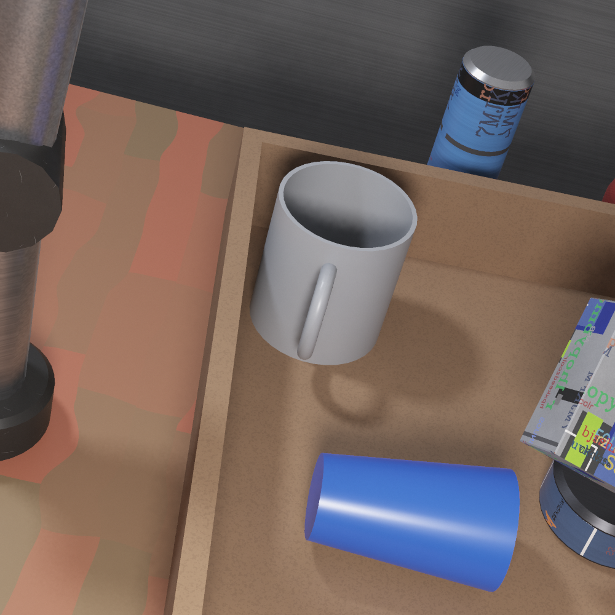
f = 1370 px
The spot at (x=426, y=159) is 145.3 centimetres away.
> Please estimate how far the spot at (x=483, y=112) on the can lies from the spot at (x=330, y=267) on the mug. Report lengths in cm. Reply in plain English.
It comes to 21 centimetres.
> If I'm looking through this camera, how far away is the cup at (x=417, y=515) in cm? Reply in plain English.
Depth: 75.2 centimetres.
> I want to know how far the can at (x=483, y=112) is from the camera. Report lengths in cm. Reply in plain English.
It's 98.3 centimetres away.
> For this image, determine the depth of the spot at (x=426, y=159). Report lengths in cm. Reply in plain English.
Based on your figure, 145.3 centimetres.
